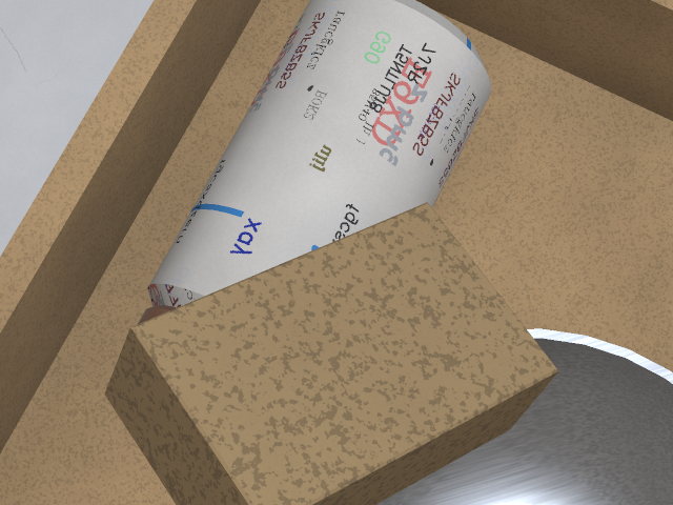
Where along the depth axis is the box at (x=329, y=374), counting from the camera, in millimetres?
401mm.
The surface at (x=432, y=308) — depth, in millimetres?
425mm.
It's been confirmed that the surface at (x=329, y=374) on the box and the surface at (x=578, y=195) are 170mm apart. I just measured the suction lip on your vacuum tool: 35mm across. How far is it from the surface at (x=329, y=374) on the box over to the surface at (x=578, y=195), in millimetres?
170mm.
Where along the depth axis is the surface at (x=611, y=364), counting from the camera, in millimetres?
479mm.
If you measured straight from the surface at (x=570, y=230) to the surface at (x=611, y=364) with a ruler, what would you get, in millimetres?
70mm.
